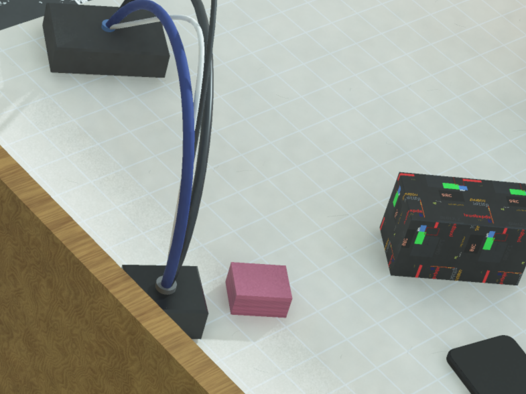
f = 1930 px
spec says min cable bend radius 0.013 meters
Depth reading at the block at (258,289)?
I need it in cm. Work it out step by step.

True span ≈ 5.6 cm
Edges: (227, 288), (291, 291)
Span in the image = √((291 - 227)² + (291 - 288)²) = 64 px
Depth = focal length · true span / span in the image = 1930 · 5.6 / 64 = 168.9 cm
